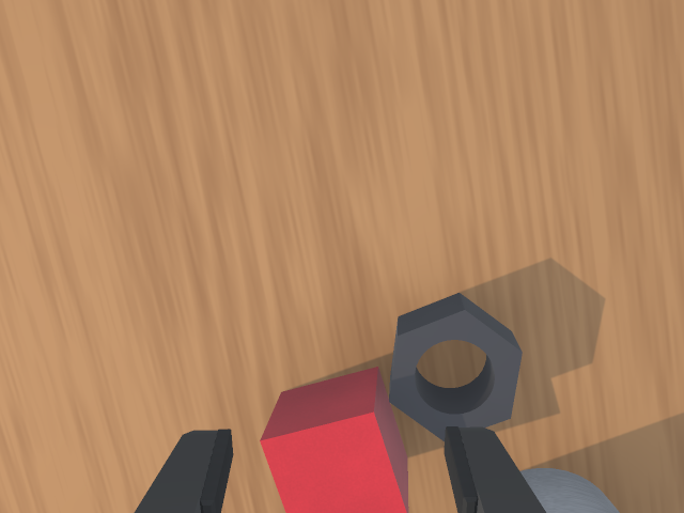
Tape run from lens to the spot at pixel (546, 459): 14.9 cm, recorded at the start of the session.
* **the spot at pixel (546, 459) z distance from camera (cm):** 14.9
